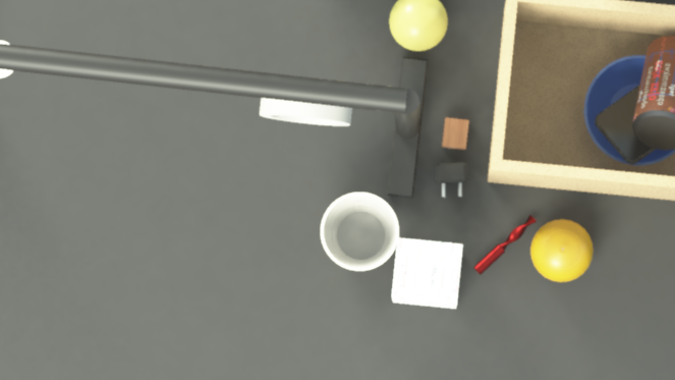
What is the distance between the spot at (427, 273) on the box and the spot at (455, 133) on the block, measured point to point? The distance is about 0.24 m.
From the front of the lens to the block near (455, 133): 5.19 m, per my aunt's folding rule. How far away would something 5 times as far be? That would be 25.95 m.
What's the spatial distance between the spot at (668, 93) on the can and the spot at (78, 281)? It comes to 0.72 m.
